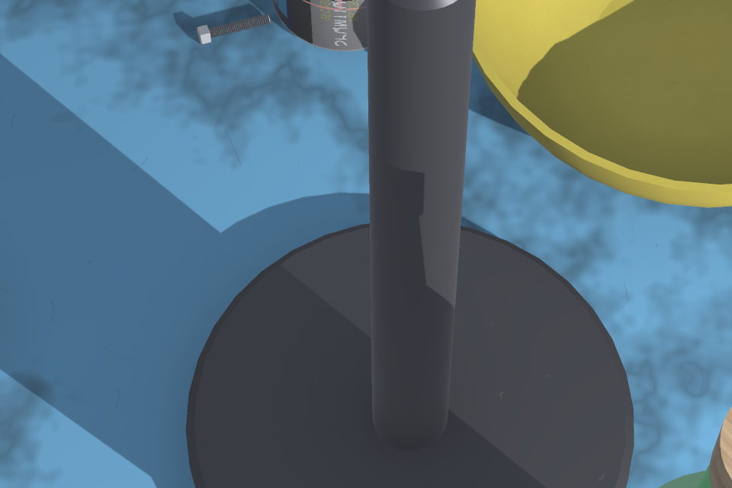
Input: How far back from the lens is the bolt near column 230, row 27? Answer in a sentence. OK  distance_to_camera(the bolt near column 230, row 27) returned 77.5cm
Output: The range from the camera to the bolt near column 230, row 27 is 77.5cm.
